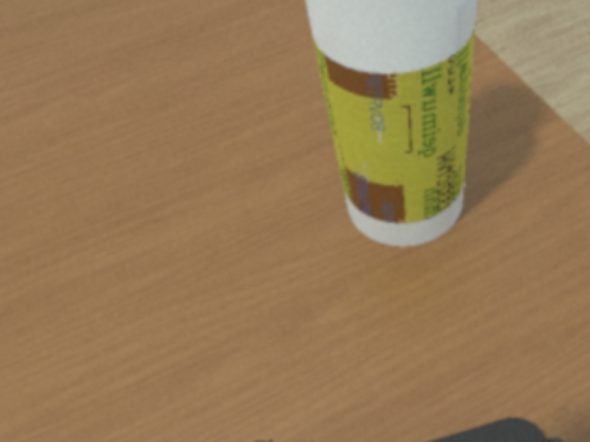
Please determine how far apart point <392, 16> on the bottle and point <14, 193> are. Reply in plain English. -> It's about 20.3 cm.
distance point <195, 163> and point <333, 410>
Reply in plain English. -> It's about 13.4 cm.
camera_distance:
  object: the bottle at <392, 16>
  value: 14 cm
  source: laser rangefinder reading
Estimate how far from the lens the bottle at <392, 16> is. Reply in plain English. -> That's 14 cm.
